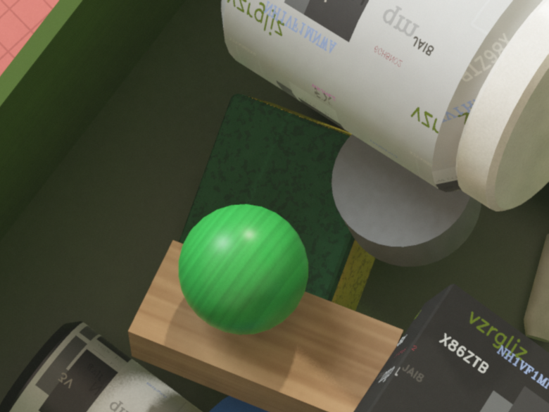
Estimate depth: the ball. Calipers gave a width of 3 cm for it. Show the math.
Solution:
Actual size ≈ 3.0 cm (from the question)
Edges: (178, 269), (307, 269)
Apparent size = 307 − 178 = 129 px
Focal length ≈ 2030 px
Distance from the camera = focal length × actual size ÷ apparent size = 2030 × 3.0 ÷ 129 = 47.2 cm
